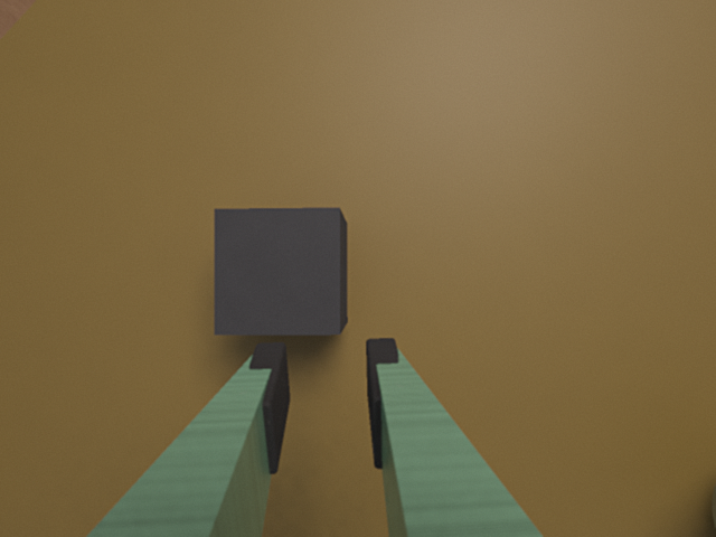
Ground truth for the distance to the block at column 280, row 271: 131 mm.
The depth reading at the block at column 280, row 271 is 131 mm.
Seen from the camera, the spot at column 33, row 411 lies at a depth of 170 mm.
